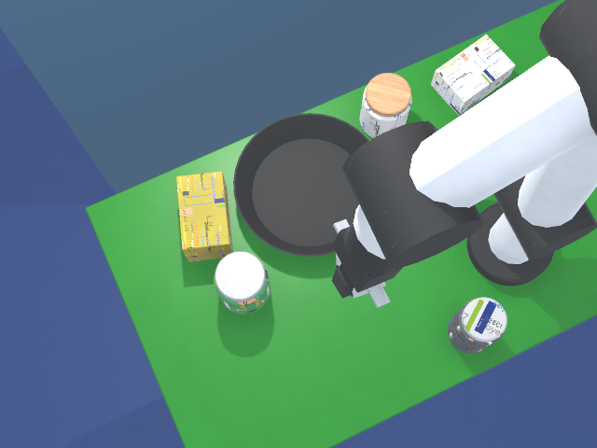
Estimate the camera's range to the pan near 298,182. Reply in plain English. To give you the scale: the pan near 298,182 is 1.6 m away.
1.6 m from the camera.

